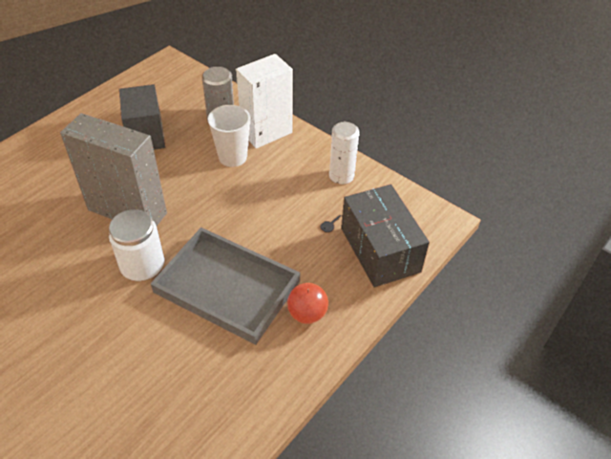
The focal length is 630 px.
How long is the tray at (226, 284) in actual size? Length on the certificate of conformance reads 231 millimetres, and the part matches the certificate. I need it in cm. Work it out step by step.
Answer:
Physical span ≈ 23.1 cm (given)
Answer: 23.1 cm
